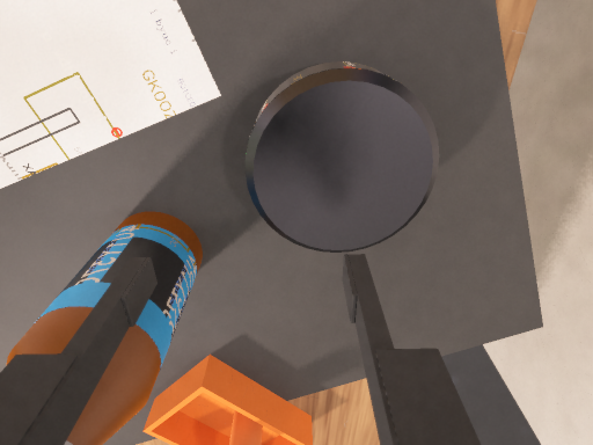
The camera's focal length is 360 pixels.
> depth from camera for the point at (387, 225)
roughly 16.6 cm
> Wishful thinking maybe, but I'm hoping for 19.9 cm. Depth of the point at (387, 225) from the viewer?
roughly 16.6 cm
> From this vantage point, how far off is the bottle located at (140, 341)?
roughly 13.6 cm
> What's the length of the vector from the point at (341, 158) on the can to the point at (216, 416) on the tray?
roughly 24.5 cm
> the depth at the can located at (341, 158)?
roughly 15 cm
